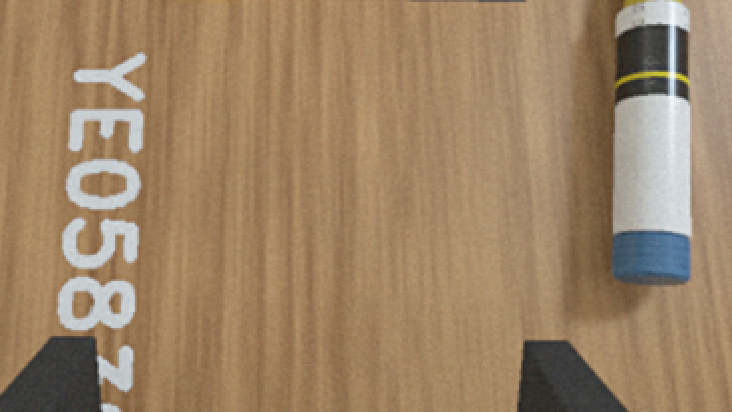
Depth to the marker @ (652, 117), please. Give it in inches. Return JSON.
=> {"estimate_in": 7.4}
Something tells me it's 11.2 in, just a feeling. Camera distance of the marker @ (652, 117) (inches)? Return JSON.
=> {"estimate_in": 7.4}
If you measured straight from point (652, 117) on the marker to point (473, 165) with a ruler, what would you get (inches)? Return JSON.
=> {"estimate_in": 1.7}
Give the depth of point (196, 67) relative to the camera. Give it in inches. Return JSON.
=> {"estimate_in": 7.6}
